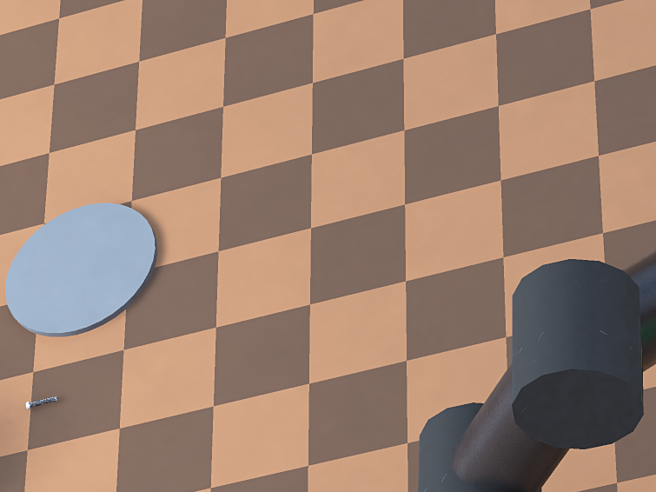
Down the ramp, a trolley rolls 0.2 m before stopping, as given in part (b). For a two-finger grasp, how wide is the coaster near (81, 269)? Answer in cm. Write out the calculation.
Distance from the camera ~ 223.8 cm
Edge pixels: (11, 311), (151, 227)
Size in the image = sqrt((151 - 11)**2 + (311 - 227)**2) = 163 px
Focal length ~ 3640 px
Real size = distance from the camera * size in the image / focal length = 223.8 * 163 / 3640 = 10.0 cm
